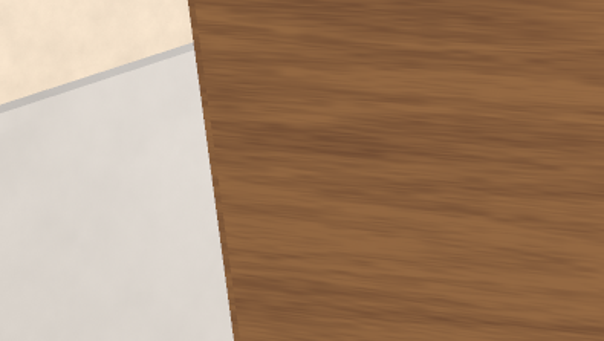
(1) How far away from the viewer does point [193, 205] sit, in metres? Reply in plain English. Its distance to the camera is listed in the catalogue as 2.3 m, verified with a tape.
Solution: Relative to the camera, point [193, 205] sits at a depth of 2.3 m.
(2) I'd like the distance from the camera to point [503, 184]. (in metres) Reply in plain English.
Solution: Measured from the camera, point [503, 184] is 1.66 m away.
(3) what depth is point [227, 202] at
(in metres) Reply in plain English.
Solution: Along the camera's viewing axis, point [227, 202] is 1.79 m out.
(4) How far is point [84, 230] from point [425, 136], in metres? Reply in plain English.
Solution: A straight line from point [84, 230] to point [425, 136] would be 0.59 m long.
